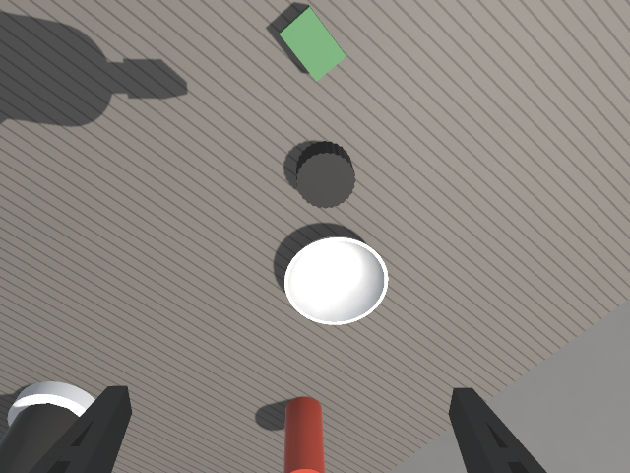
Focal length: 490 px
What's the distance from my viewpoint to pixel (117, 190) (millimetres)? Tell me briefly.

About 392 millimeters.

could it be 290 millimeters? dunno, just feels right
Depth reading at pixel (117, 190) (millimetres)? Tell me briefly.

Close to 392 millimeters.

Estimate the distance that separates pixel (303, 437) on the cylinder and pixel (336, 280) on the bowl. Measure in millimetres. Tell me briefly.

Approximately 155 millimeters.

